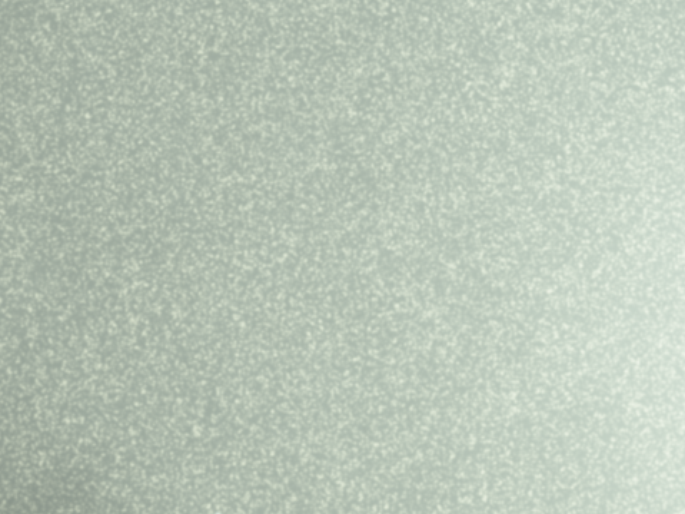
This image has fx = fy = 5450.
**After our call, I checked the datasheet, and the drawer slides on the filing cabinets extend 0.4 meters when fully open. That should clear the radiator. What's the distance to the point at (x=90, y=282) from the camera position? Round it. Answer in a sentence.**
It's 3.9 meters away.

